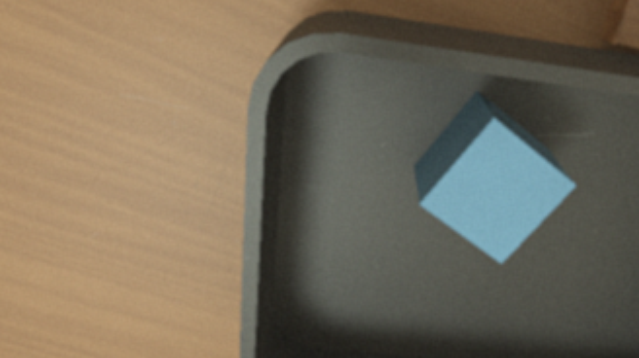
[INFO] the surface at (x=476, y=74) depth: 22.9 centimeters
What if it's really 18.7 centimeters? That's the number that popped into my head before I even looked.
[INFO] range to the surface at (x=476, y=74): 22.9 centimeters
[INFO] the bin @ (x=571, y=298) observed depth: 25.9 centimeters
